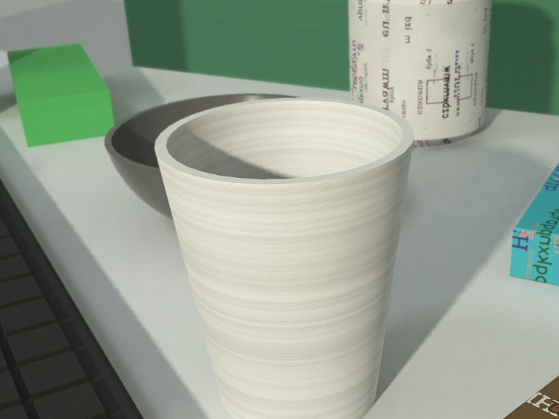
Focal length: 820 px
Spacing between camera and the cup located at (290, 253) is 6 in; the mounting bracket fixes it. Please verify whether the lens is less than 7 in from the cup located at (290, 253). yes
